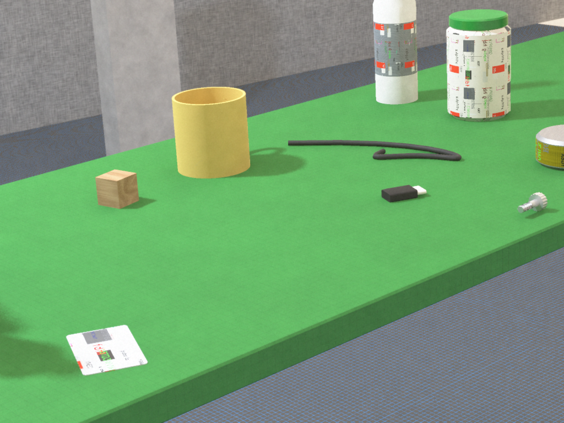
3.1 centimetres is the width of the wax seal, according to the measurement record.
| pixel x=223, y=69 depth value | 571.2 centimetres |
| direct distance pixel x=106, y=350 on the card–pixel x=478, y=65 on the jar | 78.7 centimetres |
